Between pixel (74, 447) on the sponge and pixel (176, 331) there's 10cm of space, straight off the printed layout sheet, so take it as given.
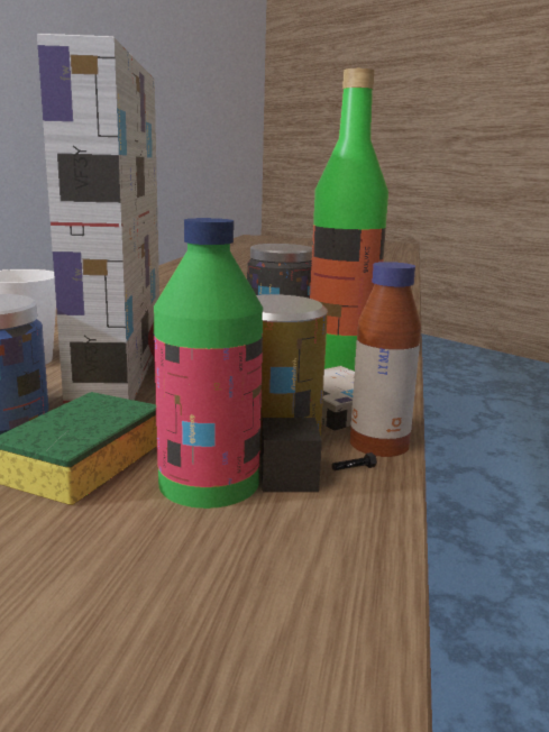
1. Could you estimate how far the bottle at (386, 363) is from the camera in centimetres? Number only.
41.6
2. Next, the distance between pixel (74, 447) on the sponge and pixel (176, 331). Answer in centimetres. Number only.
10
